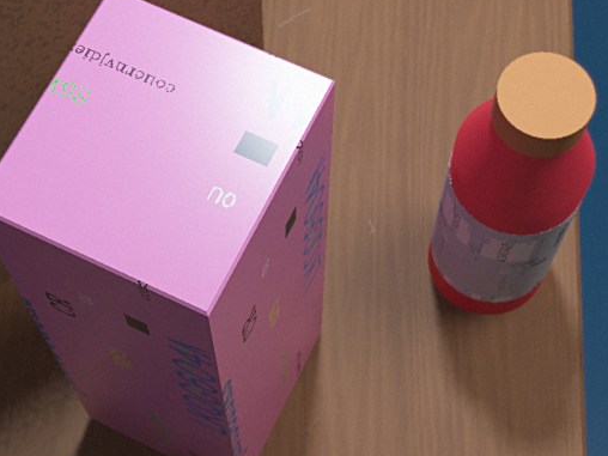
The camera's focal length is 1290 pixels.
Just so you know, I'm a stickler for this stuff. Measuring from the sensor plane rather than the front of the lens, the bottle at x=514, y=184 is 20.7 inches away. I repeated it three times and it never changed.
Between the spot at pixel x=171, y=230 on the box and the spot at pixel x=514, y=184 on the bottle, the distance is 7.2 inches.
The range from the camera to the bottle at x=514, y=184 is 20.7 inches.
